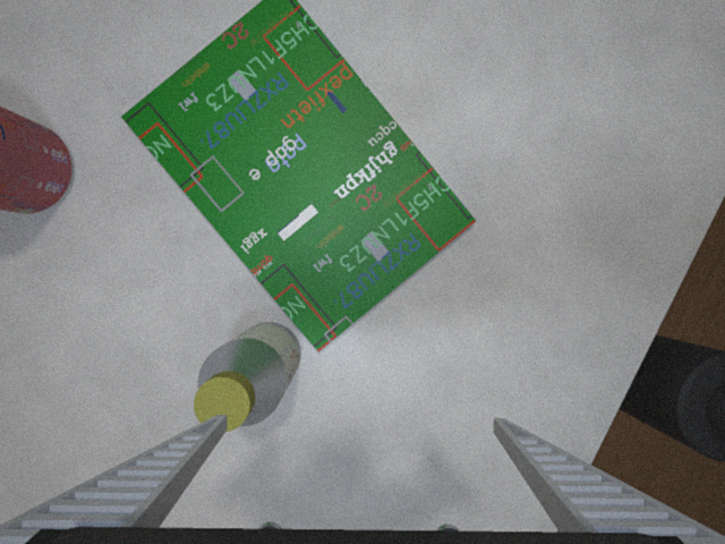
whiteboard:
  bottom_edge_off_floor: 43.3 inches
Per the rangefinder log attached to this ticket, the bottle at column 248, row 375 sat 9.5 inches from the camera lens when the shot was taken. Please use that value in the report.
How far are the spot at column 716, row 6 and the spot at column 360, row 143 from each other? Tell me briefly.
Straight line: 12.8 inches.
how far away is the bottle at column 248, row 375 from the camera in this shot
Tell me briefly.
You said it's 9.5 inches.
